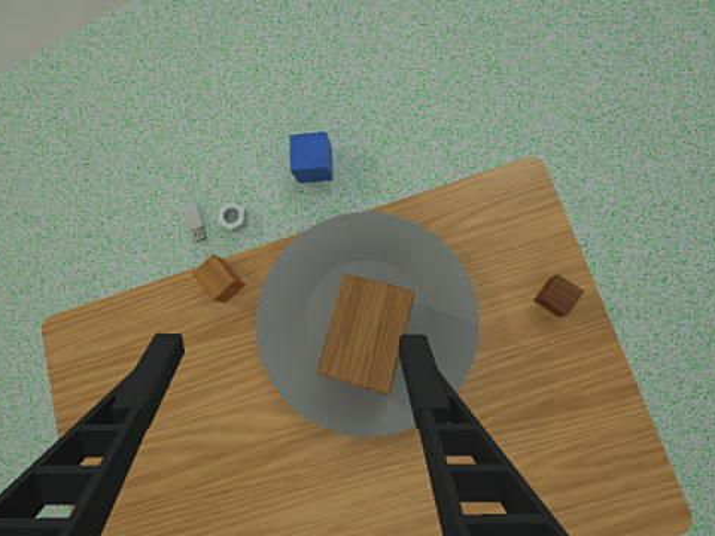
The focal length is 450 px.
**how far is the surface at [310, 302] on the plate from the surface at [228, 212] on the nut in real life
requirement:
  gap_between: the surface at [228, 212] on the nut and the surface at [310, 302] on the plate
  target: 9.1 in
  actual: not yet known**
about 5 in

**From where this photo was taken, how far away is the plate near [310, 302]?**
about 17 in

